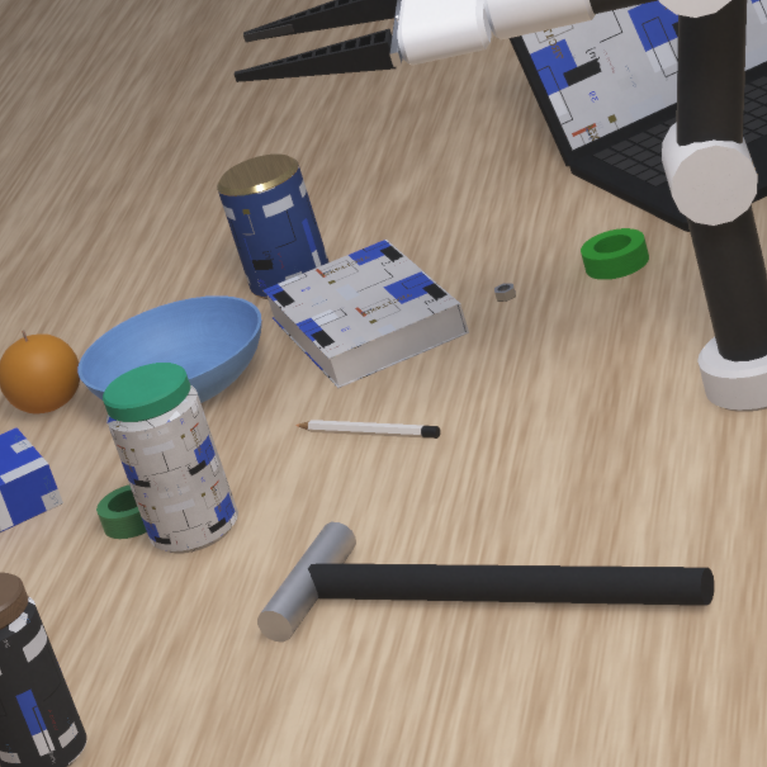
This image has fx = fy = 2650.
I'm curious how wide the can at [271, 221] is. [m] I'd estimate 0.07 m.
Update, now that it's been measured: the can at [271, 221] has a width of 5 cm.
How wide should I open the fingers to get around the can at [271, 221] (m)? 0.05 m
